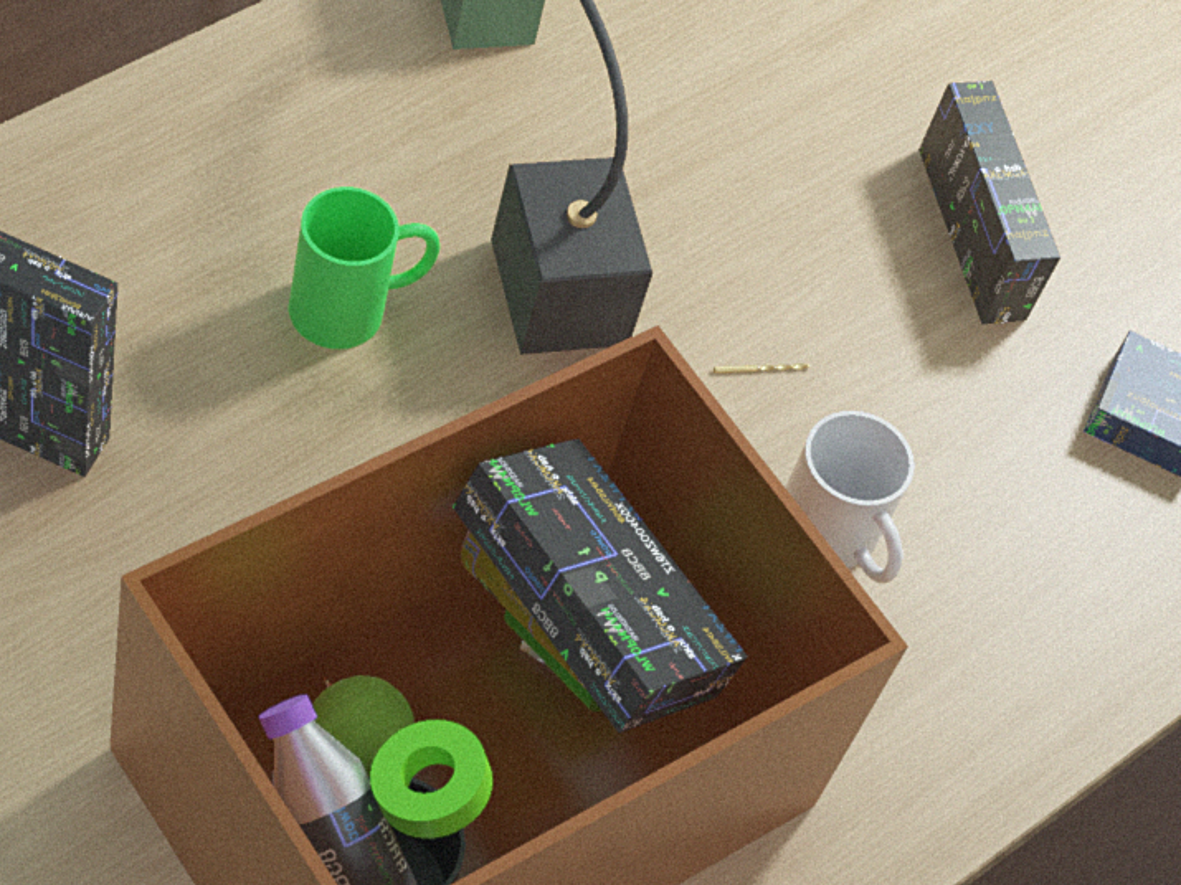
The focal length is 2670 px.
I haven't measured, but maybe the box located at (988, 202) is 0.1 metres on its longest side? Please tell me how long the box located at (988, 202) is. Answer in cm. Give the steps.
Depth ≈ 199.6 cm
Opposite edges: (946, 84), (1029, 314)
Size in the image = √((1029 - 946)² + (314 - 84)²) = 245 px
Real size = depth × size in the image / focal length = 199.6 × 245 / 2670 = 18.3 cm
